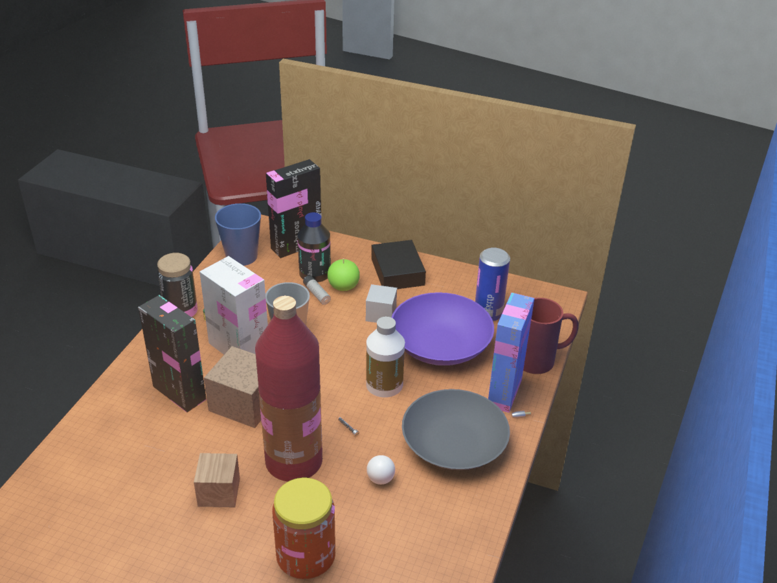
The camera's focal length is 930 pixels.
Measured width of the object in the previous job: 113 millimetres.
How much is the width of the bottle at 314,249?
59 millimetres
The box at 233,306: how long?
155 millimetres
